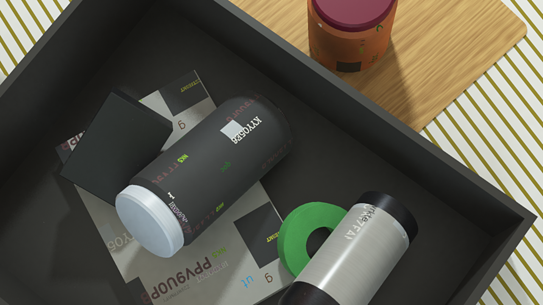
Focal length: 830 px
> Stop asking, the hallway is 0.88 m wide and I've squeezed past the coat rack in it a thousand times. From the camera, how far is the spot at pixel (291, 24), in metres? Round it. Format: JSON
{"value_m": 0.79}
